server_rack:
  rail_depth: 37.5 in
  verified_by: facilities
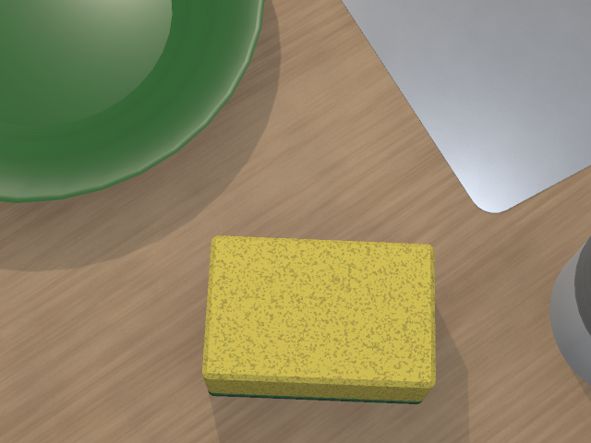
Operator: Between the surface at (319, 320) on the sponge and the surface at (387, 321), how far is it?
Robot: Looks like 1.1 in.
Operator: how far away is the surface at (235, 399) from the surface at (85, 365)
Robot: It's about 2.6 in.
